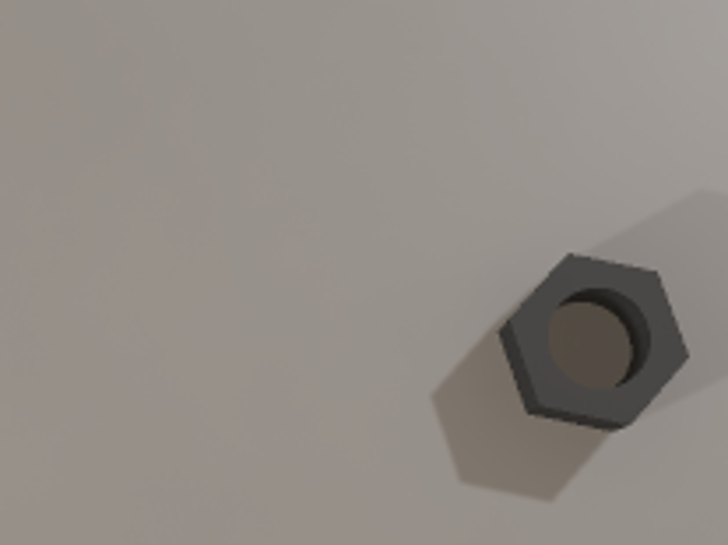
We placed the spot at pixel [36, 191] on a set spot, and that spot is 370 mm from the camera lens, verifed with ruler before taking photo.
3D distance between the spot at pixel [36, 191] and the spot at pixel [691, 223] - 170 mm
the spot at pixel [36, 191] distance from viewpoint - 370 mm
